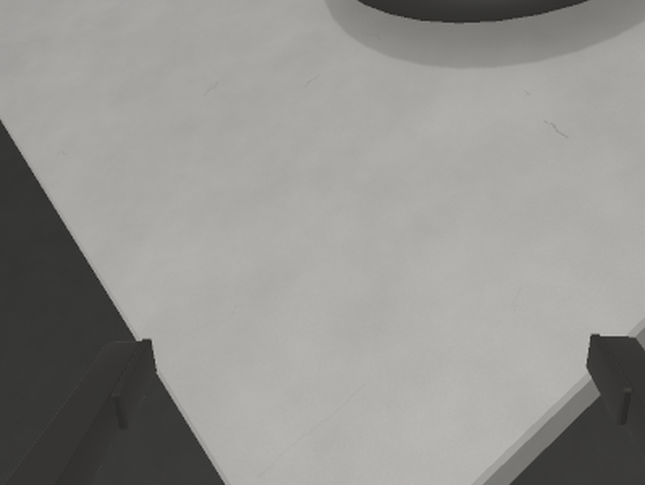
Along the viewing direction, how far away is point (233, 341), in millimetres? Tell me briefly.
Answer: Its depth is about 272 mm.
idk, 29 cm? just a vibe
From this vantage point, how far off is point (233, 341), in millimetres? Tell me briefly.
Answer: Around 272 mm.
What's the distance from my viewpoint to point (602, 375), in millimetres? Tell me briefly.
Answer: Somewhere near 104 mm.
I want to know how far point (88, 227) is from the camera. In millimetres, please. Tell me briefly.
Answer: It's roughly 339 mm from the lens.
